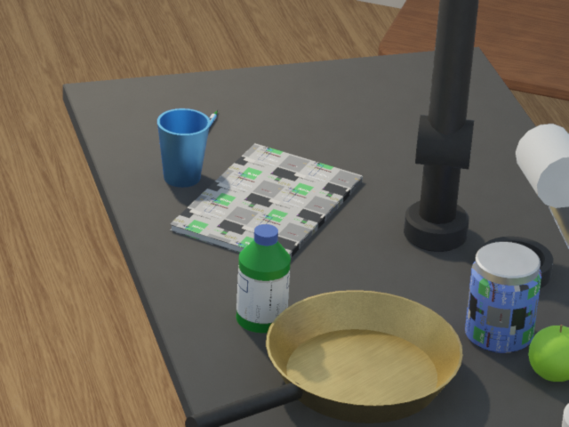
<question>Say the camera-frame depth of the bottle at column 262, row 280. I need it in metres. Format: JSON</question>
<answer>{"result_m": 2.83}</answer>
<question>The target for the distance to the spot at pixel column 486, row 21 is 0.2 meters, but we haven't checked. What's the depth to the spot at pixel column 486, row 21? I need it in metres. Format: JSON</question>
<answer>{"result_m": 4.5}</answer>
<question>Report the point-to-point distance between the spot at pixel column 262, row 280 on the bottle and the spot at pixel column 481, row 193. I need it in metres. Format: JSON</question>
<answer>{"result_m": 0.48}</answer>
